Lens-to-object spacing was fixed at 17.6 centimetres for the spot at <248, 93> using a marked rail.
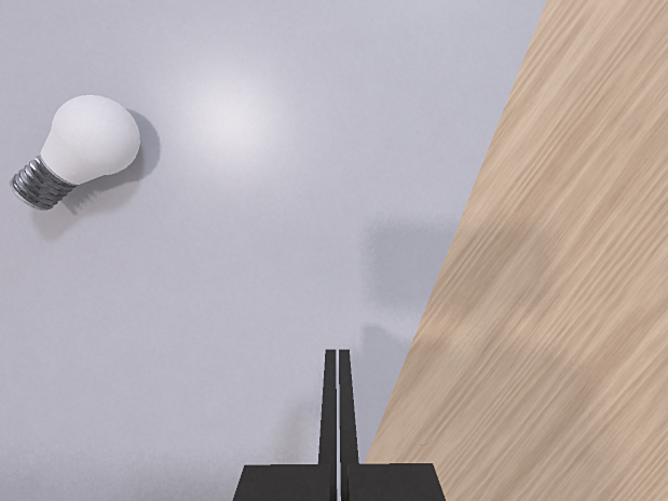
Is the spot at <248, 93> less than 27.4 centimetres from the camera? yes
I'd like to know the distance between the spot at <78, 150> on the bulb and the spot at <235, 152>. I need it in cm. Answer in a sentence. I get 5.7 centimetres.
